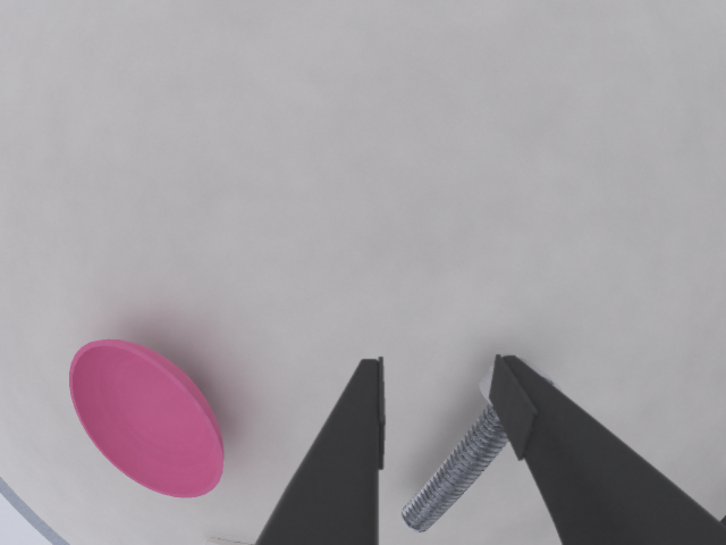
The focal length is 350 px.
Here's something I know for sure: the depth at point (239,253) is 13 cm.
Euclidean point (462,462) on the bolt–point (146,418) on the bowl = 15 cm
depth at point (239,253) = 13 cm
